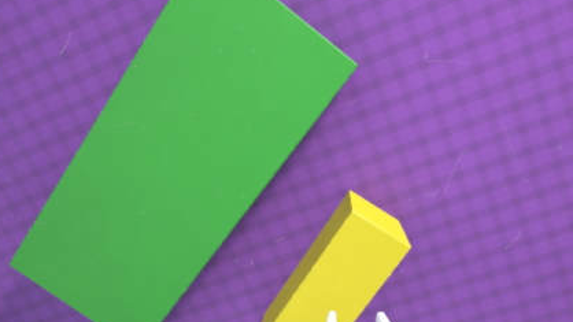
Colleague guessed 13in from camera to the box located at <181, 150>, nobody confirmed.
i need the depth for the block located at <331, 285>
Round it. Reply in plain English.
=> The distance from the camera to the block located at <331, 285> is 9in.
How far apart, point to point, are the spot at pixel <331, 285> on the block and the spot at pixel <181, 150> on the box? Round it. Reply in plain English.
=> The distance from the spot at pixel <331, 285> on the block to the spot at pixel <181, 150> on the box is 5in.
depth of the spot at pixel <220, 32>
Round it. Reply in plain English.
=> In camera coordinates, the spot at pixel <220, 32> has a depth of 9in.
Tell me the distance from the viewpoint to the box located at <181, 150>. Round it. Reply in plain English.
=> The box located at <181, 150> is at a depth of 10in.
